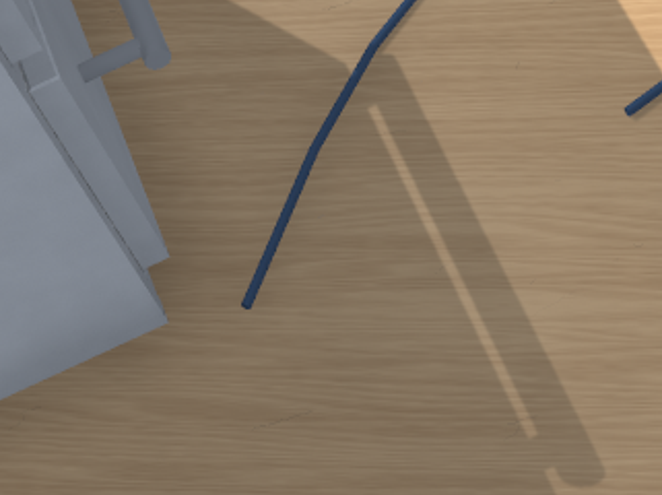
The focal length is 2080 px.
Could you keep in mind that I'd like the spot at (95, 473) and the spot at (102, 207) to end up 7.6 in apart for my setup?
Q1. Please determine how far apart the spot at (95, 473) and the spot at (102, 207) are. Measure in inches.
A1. 4.1 in.

